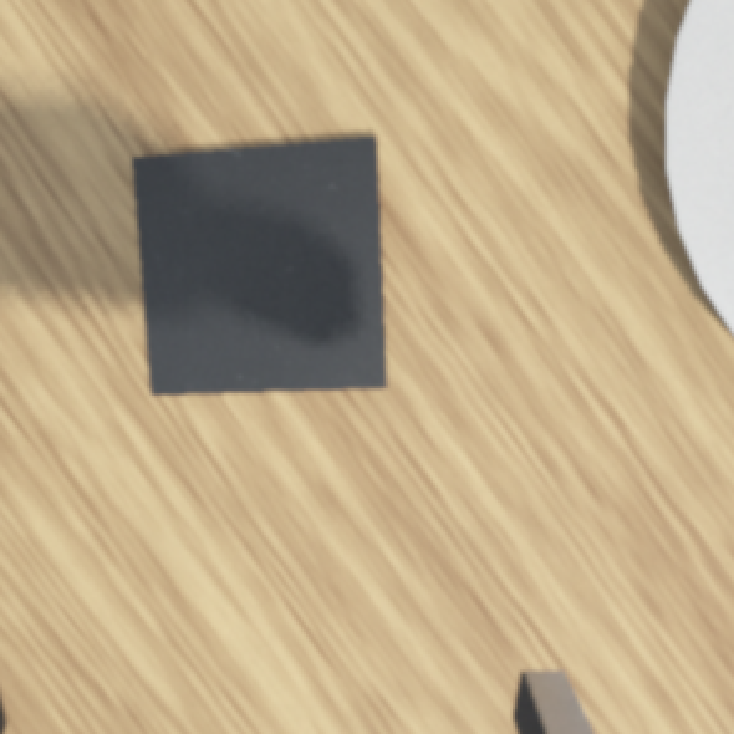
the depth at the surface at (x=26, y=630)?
0.267 m
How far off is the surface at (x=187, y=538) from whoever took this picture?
0.259 m
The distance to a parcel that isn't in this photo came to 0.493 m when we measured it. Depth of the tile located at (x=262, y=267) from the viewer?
0.243 m
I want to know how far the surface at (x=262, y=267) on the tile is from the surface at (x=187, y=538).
0.084 m
